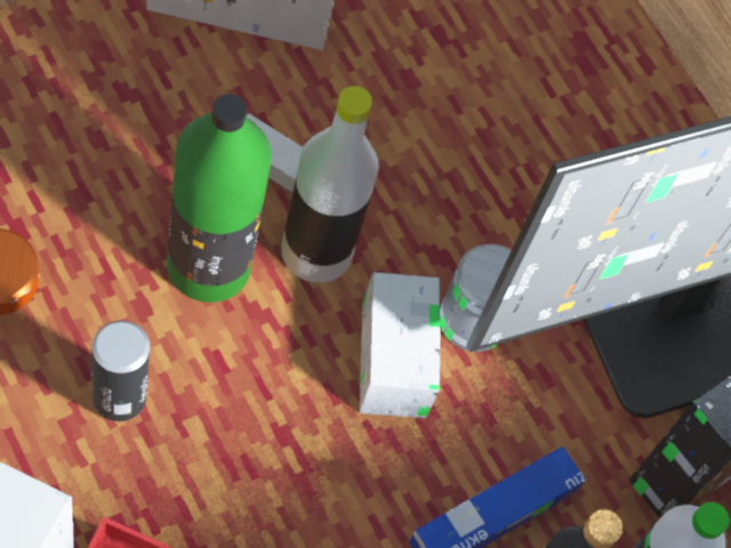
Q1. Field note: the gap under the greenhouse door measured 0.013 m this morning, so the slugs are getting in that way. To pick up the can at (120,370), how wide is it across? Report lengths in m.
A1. Approximately 0.05 m

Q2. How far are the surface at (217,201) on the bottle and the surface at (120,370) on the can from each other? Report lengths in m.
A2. Approximately 0.18 m

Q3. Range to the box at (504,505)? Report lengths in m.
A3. Approximately 1.68 m

